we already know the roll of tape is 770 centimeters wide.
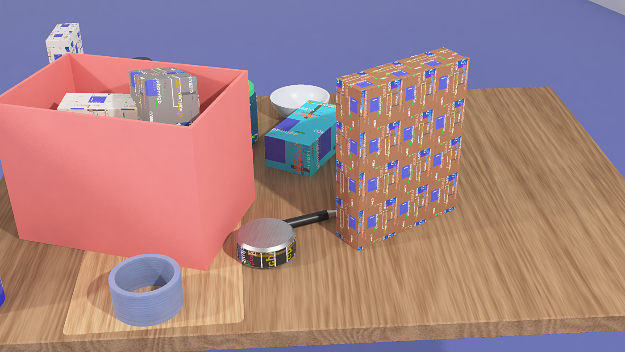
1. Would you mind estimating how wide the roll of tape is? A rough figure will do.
770 centimeters can't be right. It looks like about 9 centimeters.
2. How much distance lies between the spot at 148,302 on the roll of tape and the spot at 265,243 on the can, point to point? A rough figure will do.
roughly 19 centimeters
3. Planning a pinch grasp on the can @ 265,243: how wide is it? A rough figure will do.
roughly 8 centimeters
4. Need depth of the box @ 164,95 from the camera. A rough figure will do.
roughly 104 centimeters
